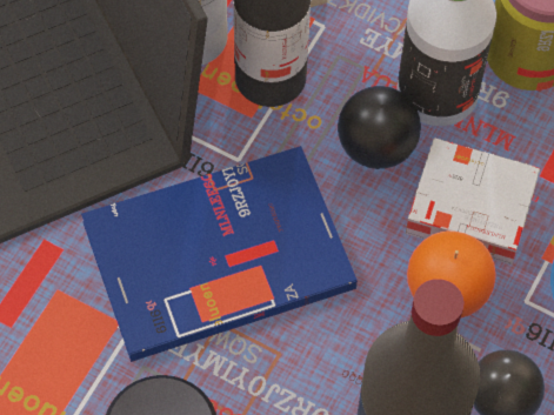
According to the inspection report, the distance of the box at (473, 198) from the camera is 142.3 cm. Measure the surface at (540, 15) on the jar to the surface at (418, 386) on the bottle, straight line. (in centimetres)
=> I get 38.9 cm.
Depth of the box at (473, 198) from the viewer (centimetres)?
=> It's 142.3 cm.
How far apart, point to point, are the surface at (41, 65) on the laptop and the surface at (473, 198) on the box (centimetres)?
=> Straight line: 37.7 cm.
